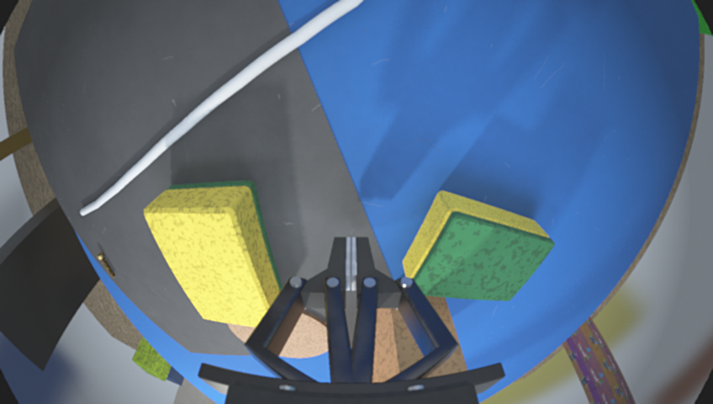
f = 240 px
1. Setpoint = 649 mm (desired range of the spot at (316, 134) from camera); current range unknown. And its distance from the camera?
Roughly 112 mm.
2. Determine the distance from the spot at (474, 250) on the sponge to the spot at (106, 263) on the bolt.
Roughly 336 mm.
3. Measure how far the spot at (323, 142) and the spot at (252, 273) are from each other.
Roughly 76 mm.
